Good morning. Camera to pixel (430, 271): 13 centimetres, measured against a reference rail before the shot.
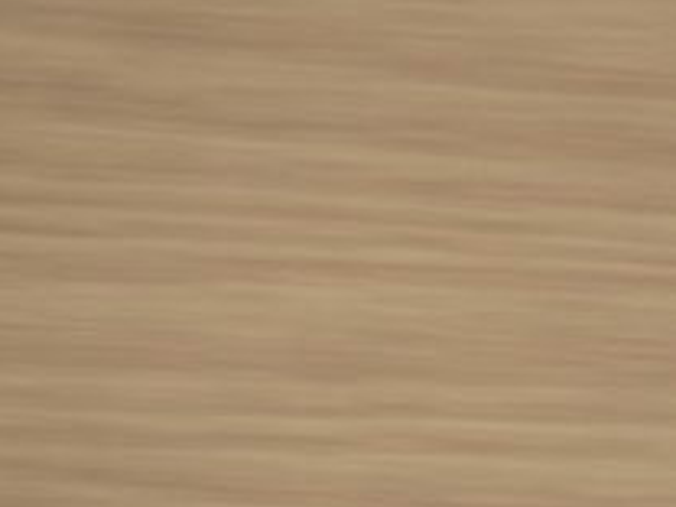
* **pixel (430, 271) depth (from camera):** 13 centimetres
